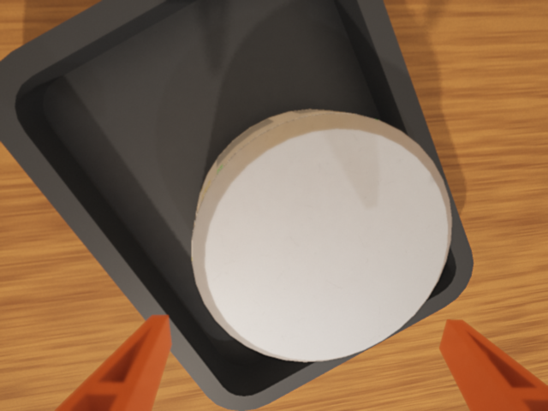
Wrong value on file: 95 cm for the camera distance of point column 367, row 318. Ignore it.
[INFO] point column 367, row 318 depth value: 11.8 cm
